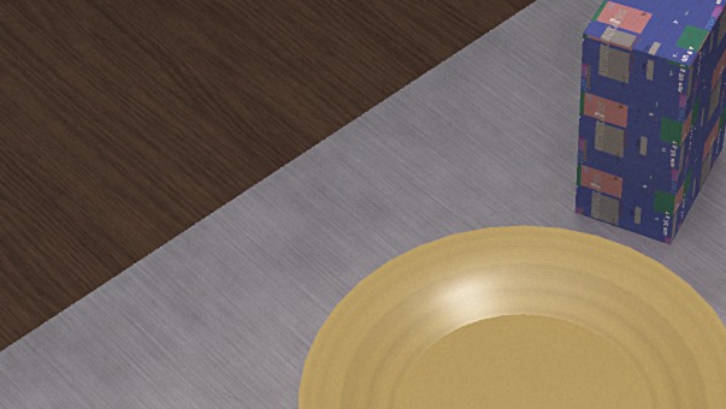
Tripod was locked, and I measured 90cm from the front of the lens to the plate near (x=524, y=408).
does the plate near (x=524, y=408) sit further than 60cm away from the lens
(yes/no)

Yes

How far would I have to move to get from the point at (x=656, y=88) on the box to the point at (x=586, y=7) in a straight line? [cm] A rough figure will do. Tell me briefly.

It comes to 22cm.

